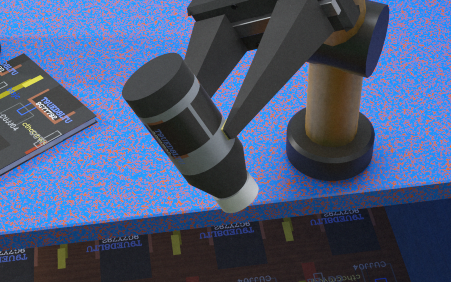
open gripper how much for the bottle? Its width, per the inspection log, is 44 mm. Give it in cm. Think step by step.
Actual size = 4.4 cm (given)
Answer: 4.4 cm
